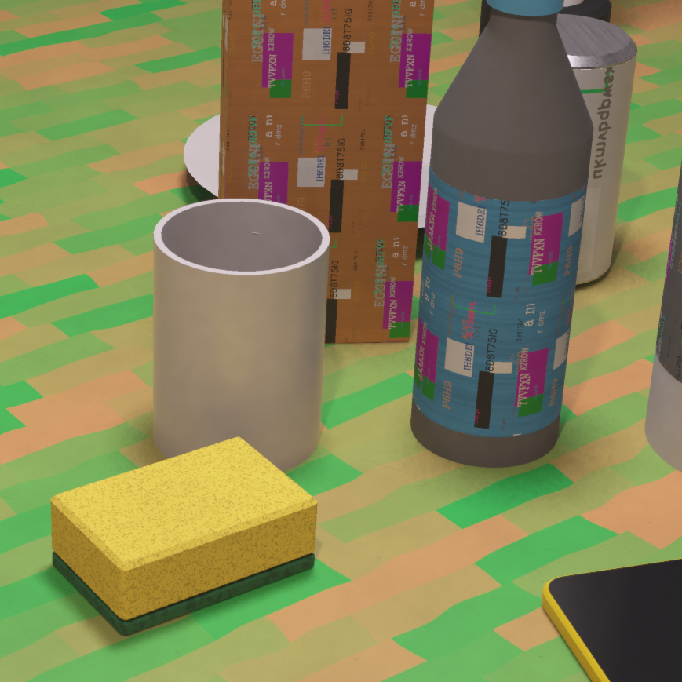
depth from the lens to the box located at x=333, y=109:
87 cm
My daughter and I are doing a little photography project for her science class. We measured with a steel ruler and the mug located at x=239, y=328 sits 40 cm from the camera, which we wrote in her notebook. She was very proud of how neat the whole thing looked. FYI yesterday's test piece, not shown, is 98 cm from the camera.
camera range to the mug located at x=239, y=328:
40 cm
